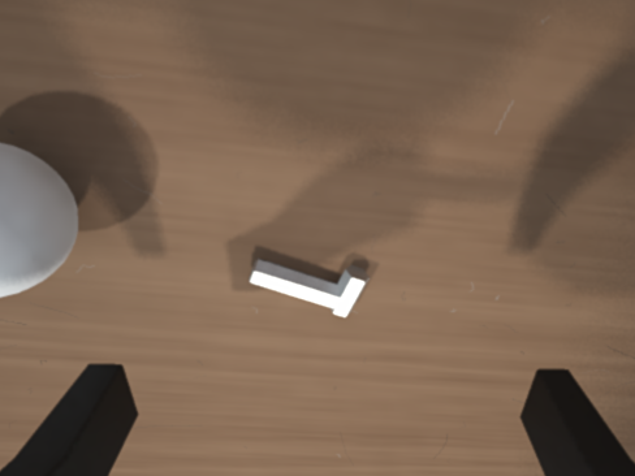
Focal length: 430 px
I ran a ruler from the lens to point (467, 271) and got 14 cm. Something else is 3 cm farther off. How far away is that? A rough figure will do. 17 cm.
